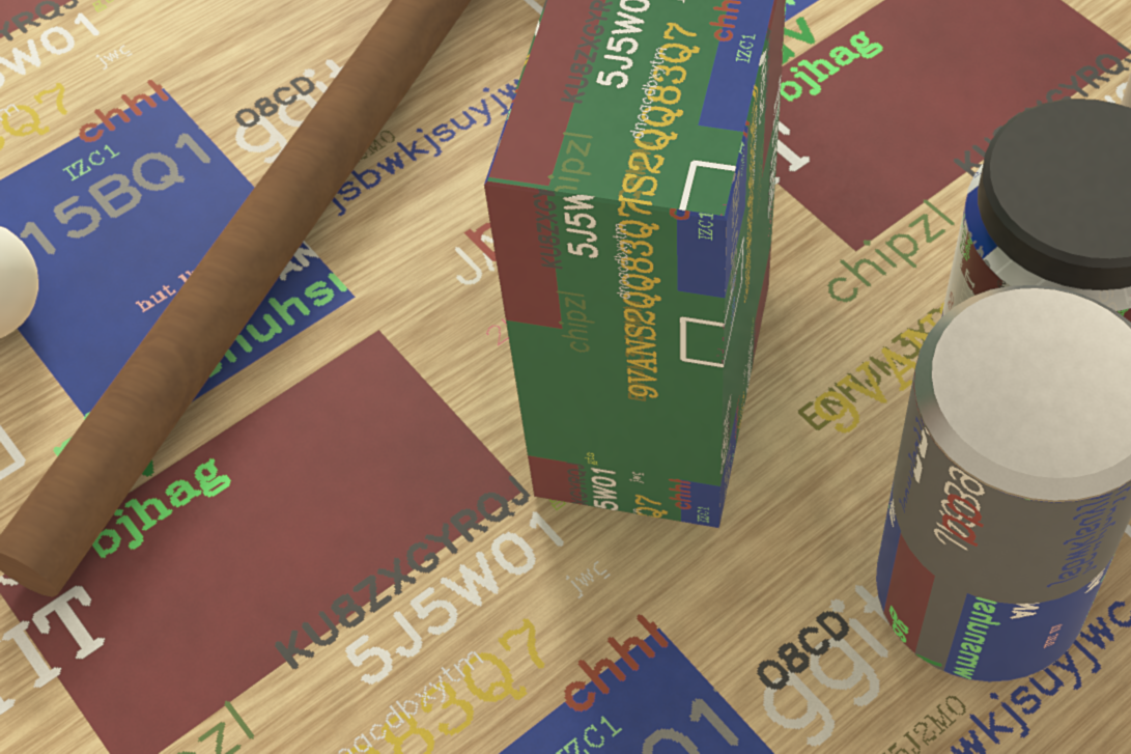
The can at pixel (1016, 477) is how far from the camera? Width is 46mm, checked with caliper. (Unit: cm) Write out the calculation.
Physical span: about 4.6 cm (as stated)
Opposite edges: (902, 433), (1122, 531)
Apparent span = sqrt((1122 - 902)^2 + (531 - 433)^2) = 241 px
Focal length: about 1700 px
Distance = focal length * physical span / apparent span = 1700 * 4.6 / 241 = 32.4 cm
